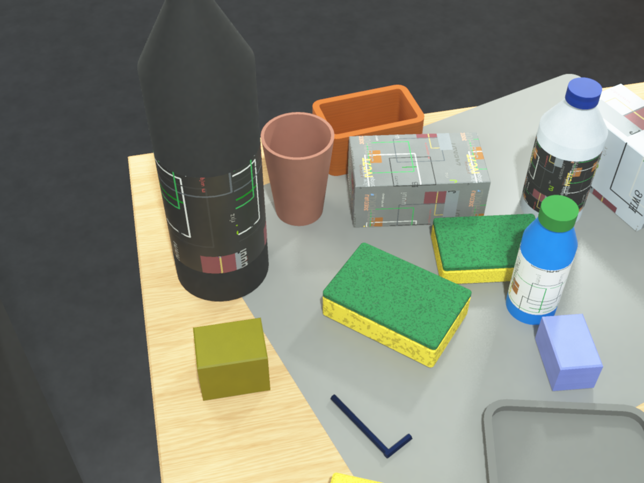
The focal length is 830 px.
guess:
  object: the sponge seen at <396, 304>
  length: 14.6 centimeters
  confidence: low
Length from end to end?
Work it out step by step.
Distance from the camera ~ 72.9 cm
Edges: (337, 273), (455, 331)
Apparent size = sqrt((455 - 337)**2 + (331 - 273)**2) = 131 px
True size = distance from the camera * apparent size / focal length = 72.9 * 131 / 830 = 11.5 cm
